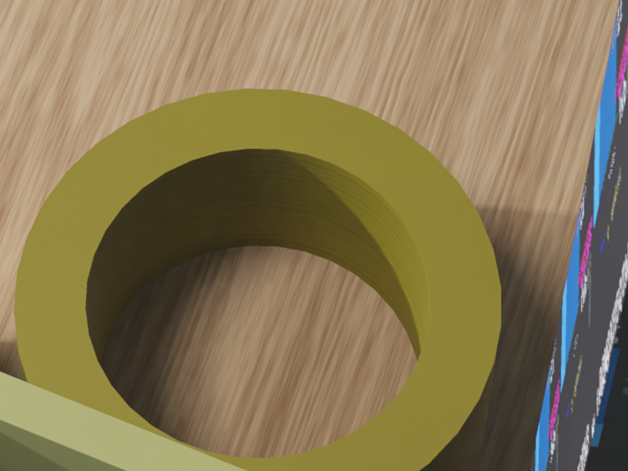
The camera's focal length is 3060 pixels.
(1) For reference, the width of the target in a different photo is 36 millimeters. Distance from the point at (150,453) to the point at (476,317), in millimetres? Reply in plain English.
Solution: Somewhere around 163 millimeters.
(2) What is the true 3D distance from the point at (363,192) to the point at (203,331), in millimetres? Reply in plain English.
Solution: Looks like 58 millimeters.
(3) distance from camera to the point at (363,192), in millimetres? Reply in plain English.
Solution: Approximately 692 millimeters.
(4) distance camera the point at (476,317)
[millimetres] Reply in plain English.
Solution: That's 672 millimeters.
